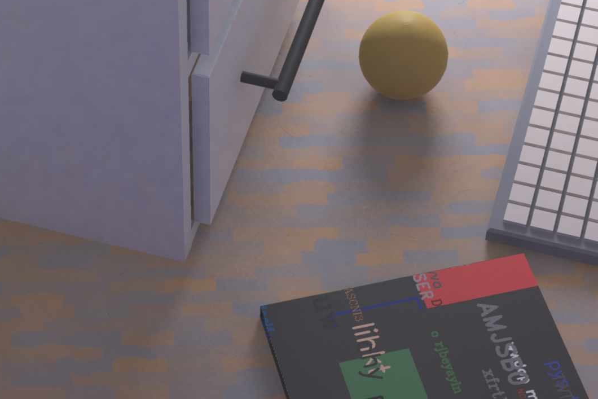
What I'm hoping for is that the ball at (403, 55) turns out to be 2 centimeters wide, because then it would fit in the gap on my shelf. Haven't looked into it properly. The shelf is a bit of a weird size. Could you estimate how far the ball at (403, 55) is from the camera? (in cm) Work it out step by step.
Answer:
True size ≈ 6.5 cm
Edges: (363, 35), (443, 74)
Apparent size = √((443 − 363)² + (74 − 35)²) = 89 px
Focal length ≈ 1840 px
Depth = focal length × true size ÷ apparent size = 1840 × 6.5 ÷ 89 = 134.4 cm
